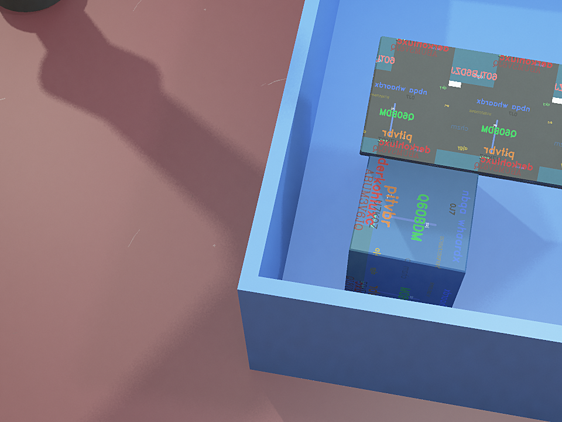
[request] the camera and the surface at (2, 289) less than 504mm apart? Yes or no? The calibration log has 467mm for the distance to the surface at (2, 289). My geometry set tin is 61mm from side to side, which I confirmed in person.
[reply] Yes
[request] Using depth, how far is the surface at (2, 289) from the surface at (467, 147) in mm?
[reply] The direct distance between the surface at (2, 289) and the surface at (467, 147) works out to 273mm.
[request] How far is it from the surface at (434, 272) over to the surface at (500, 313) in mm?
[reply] The segment joining the surface at (434, 272) and the surface at (500, 313) has a length of 77mm.
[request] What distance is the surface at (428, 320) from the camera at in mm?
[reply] The camera is separated from the surface at (428, 320) by 343mm.
